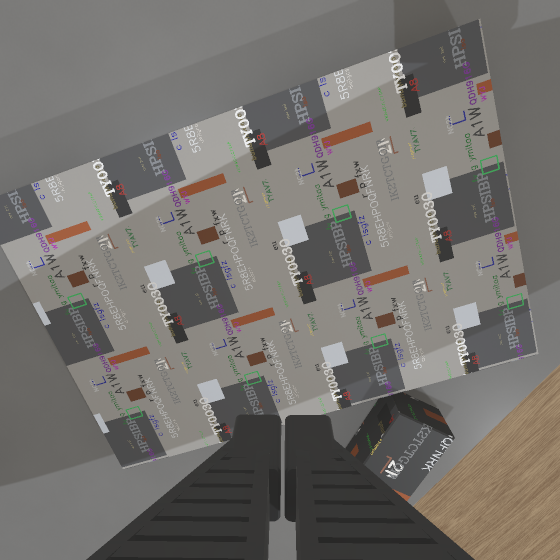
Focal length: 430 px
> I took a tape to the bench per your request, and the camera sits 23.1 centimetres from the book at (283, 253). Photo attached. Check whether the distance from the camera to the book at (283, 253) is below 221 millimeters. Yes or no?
No.
